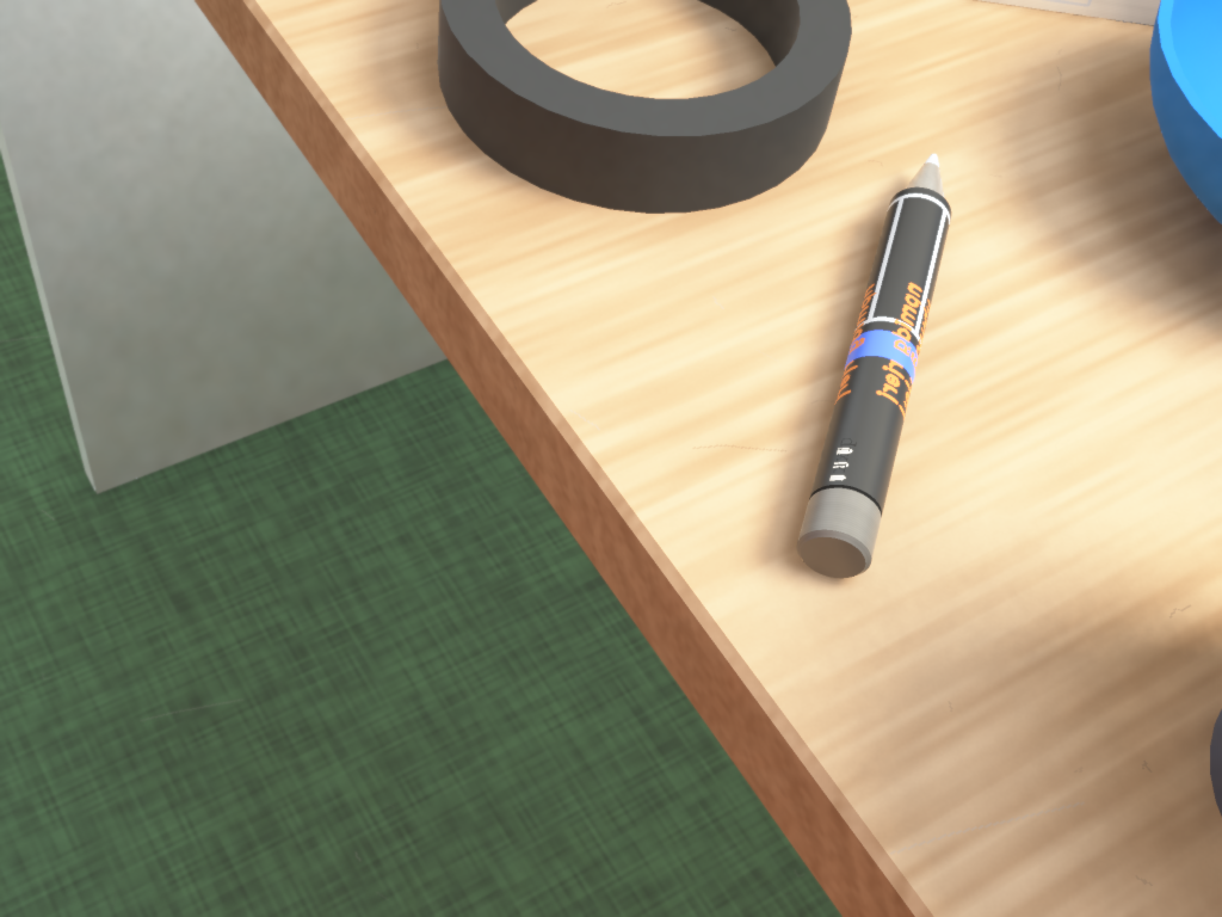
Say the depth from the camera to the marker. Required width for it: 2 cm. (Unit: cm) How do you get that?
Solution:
Real span ~ 1.5 cm
Edge pixels: (847, 356), (914, 373)
Span in the image = sqrt((914 - 847)**2 + (373 - 356)**2) = 69 px
Focal length ~ 1560 px
Depth = focal length * real span / span in the image = 1560 * 1.5 / 69 = 33.9 cm
